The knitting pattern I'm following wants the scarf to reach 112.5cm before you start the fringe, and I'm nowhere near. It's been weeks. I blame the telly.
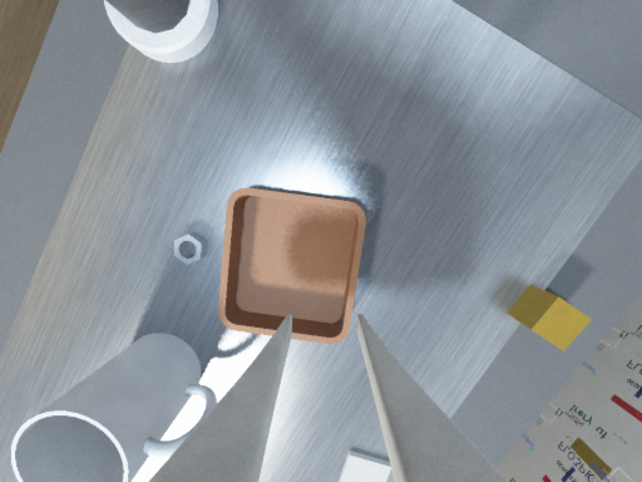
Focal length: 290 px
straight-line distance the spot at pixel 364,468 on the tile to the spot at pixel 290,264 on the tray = 23.5cm
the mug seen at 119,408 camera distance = 21cm
